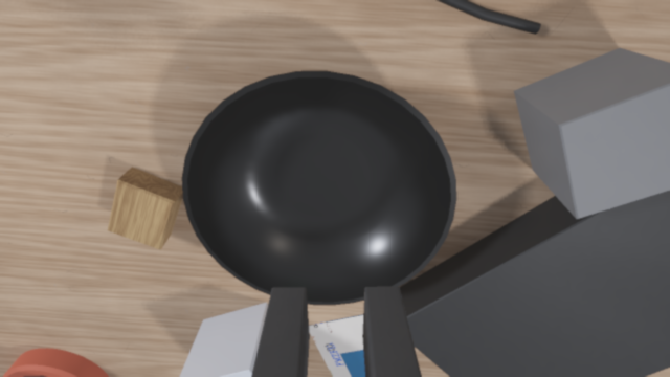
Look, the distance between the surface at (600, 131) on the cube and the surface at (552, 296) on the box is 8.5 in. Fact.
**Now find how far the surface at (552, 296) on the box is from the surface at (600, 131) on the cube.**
8.5 in

